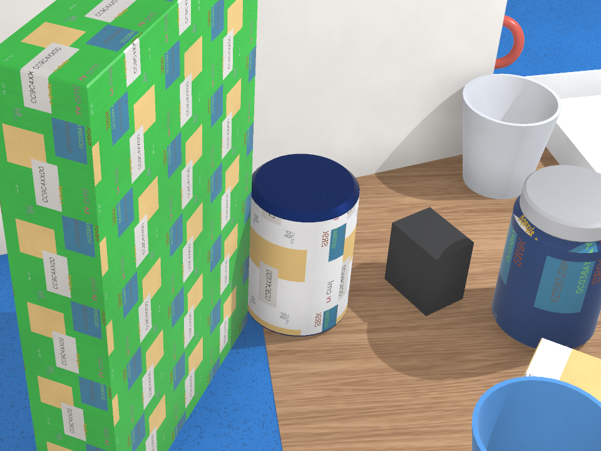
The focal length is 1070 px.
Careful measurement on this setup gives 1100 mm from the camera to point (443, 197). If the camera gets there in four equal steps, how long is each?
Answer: 275 mm
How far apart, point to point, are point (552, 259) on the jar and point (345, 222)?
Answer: 169 mm
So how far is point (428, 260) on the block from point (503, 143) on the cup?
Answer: 187 mm
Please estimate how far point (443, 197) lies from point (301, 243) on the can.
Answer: 286 mm
